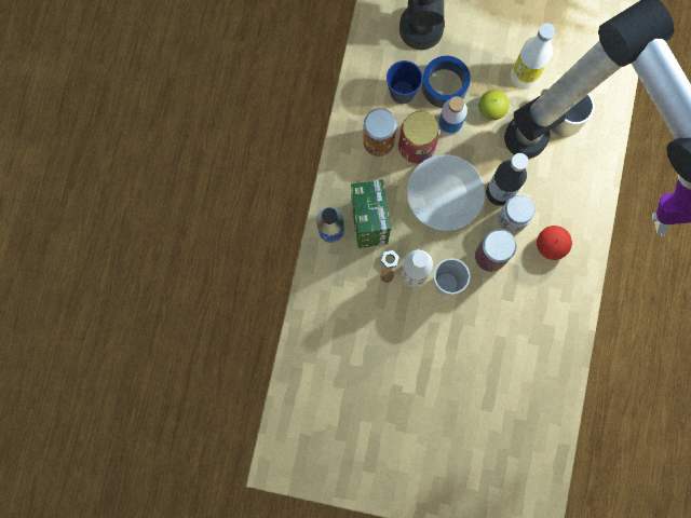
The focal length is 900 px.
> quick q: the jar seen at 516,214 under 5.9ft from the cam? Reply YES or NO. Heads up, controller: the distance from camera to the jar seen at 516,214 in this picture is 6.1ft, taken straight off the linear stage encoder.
NO
